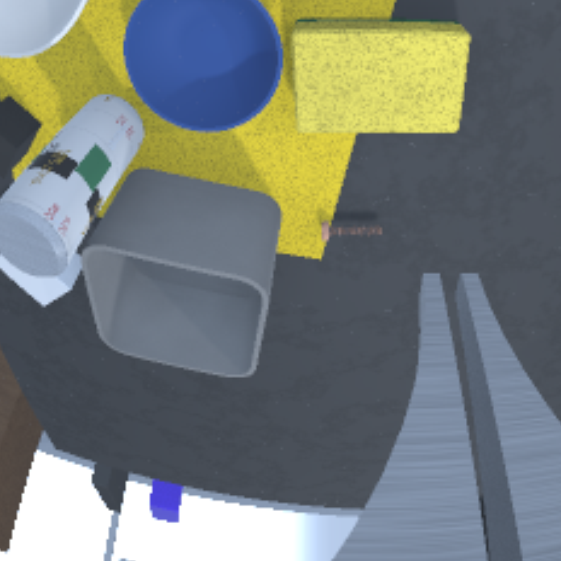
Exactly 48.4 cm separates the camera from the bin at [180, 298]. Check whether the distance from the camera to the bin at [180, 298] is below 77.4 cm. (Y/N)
Y
